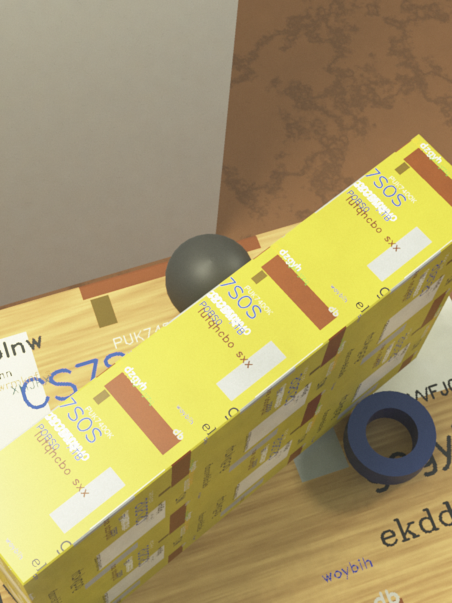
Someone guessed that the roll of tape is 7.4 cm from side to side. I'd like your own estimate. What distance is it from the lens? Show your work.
True size ≈ 5.3 cm
Edges: (352, 413), (426, 462)
Size in pixels = √((426 − 352)² + (462 − 413)²) = 89 px
Focal length ≈ 1230 px
Depth = focal length × true size ÷ size in pixels = 1230 × 5.3 ÷ 89 = 73.2 cm
